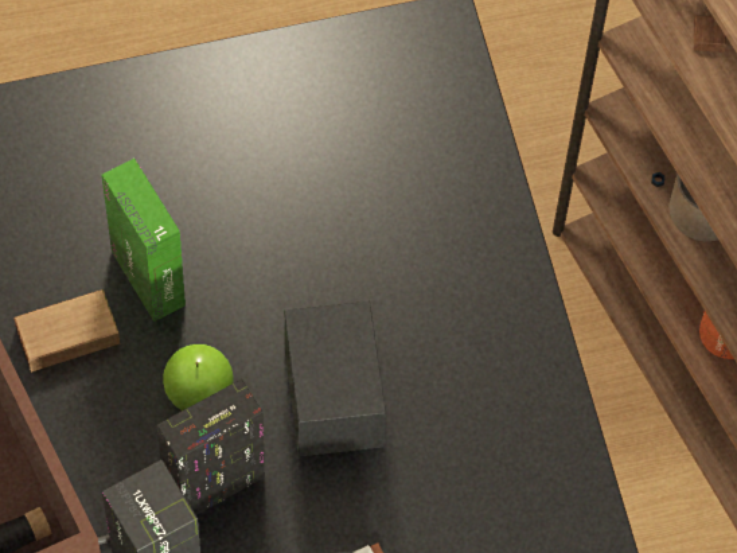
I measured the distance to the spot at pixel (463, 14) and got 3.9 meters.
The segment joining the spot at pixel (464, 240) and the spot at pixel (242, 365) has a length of 0.3 meters.
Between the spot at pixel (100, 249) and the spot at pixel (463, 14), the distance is 0.6 meters.
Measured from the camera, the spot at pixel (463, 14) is 3.9 meters away.
